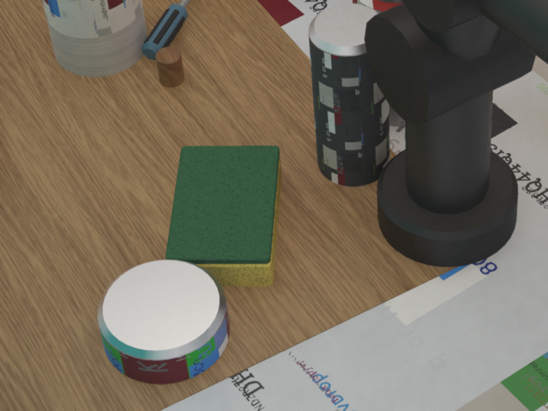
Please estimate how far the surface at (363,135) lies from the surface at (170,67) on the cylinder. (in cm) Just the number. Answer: 19
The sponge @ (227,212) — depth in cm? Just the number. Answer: 110
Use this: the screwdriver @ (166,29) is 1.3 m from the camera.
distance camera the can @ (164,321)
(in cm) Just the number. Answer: 106.3
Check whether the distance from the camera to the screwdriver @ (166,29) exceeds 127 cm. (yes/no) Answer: Yes.
